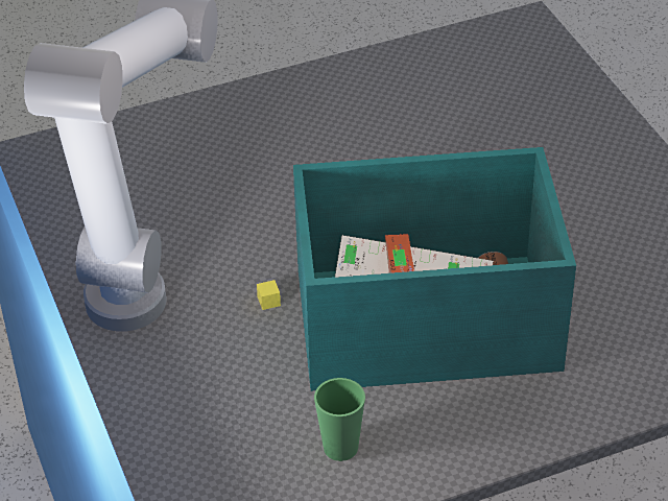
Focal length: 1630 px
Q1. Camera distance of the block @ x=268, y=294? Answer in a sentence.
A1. The block @ x=268, y=294 sits about 8.3 feet away.

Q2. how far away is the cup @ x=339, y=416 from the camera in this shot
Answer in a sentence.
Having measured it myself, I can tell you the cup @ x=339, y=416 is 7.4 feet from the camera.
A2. The camera is 7.4 feet from the cup @ x=339, y=416.

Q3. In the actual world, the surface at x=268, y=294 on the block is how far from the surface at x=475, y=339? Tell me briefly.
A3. 1.1 feet

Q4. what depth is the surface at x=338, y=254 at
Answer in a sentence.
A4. That's 8.5 feet.

